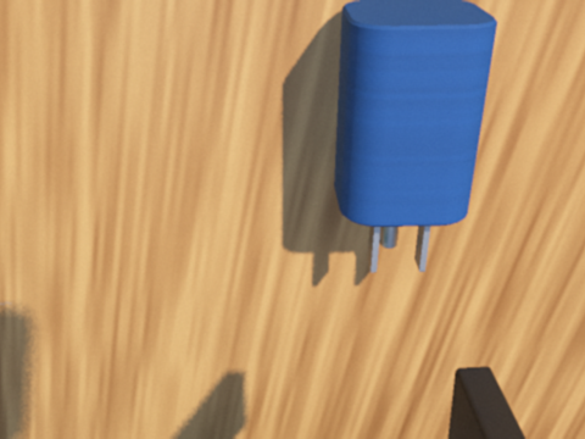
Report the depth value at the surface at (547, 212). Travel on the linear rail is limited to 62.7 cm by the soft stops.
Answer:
19.5 cm
